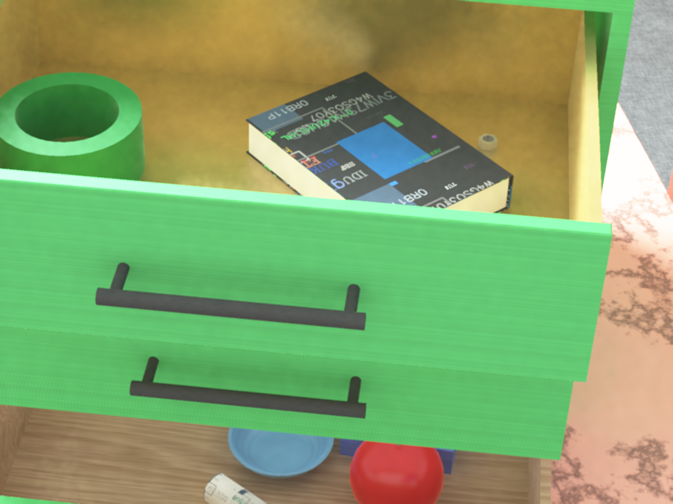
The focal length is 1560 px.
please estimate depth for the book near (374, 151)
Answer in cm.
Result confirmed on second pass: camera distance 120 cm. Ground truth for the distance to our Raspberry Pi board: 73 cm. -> 120 cm
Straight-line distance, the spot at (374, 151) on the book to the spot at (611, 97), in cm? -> 20 cm
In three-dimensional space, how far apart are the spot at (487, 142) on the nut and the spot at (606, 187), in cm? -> 53 cm
